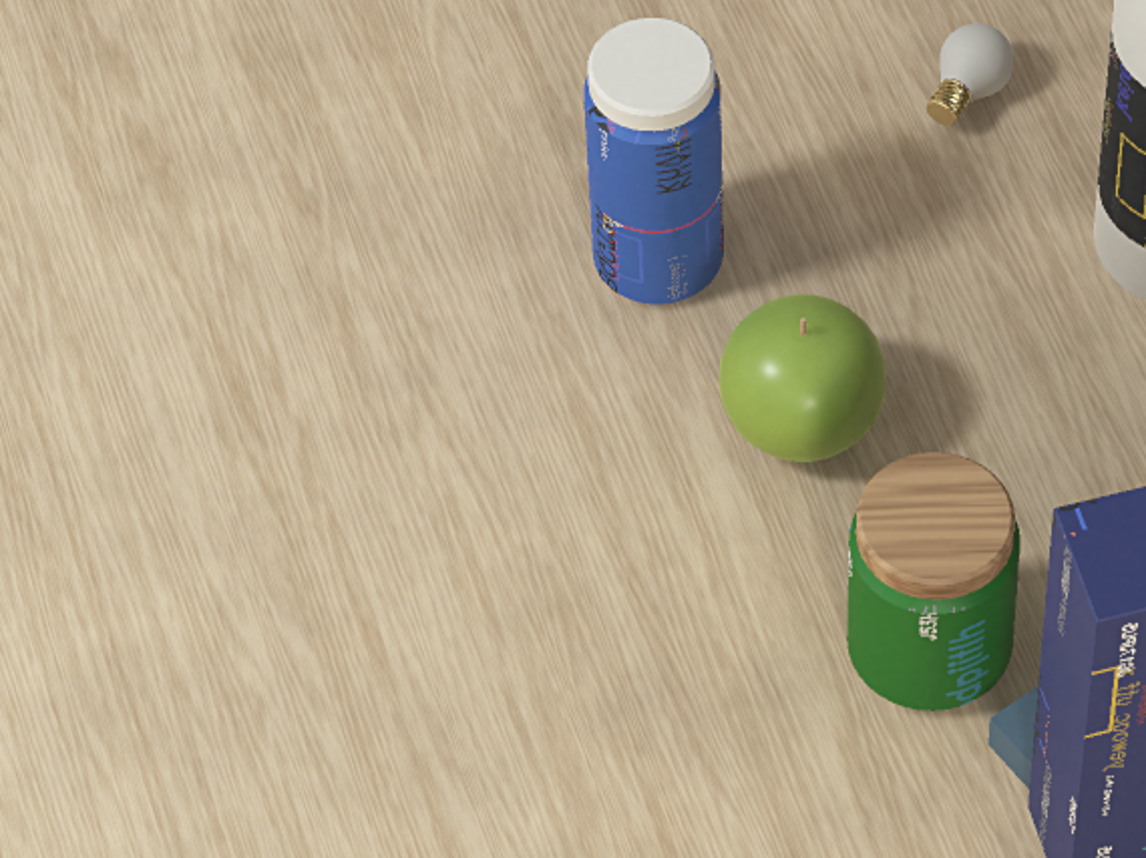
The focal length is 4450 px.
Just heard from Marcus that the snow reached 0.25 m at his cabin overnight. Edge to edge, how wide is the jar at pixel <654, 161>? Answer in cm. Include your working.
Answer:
Depth ≈ 205.0 cm
Edge pixels: (587, 162), (719, 159)
Size in the image = √((719 - 587)² + (162 - 159)²) = 132 px
Actual size = depth · size in the image / focal length = 205.0 · 132 / 4450 = 6.1 cm
